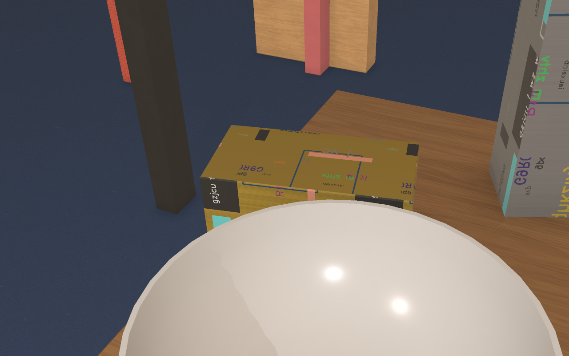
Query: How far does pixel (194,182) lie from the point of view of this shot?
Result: 181.2 cm
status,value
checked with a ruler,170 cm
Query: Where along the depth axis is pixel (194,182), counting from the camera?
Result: 170 cm
